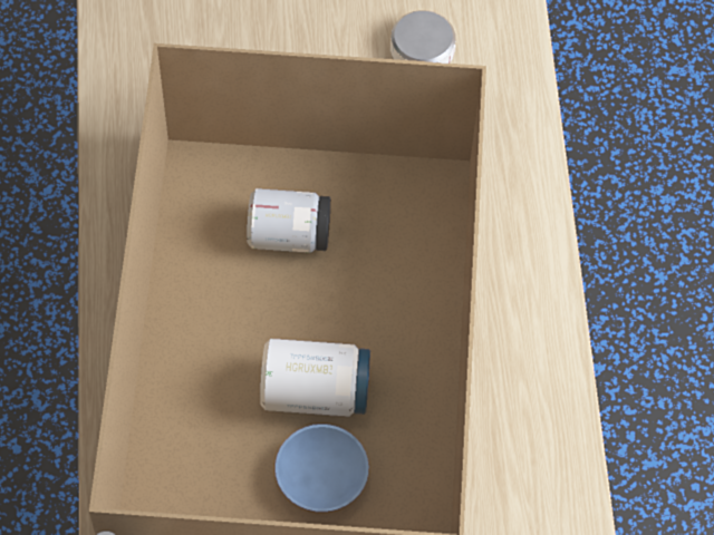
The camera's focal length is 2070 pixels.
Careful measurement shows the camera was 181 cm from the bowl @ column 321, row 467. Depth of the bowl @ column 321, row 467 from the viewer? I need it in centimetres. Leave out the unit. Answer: 181
